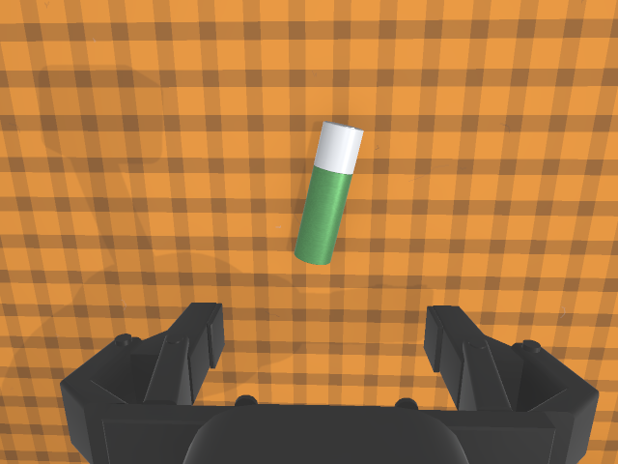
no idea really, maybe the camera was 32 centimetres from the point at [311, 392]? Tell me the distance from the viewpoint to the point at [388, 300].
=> about 17.4 centimetres
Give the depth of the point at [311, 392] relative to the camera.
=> about 18.8 centimetres
